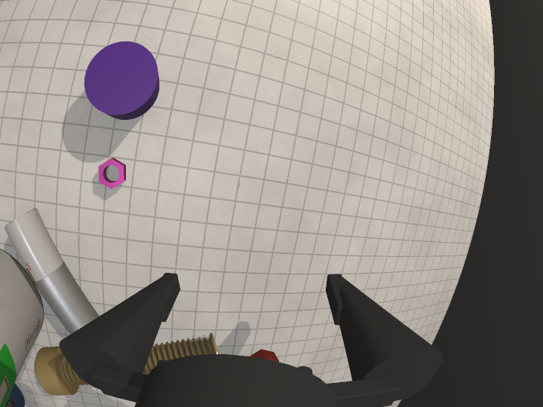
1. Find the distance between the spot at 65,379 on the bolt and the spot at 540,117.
Around 631 mm
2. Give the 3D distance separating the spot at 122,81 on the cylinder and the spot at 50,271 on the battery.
Around 94 mm
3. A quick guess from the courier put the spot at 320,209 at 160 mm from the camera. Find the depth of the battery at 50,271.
Around 100 mm
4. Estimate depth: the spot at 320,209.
Around 167 mm
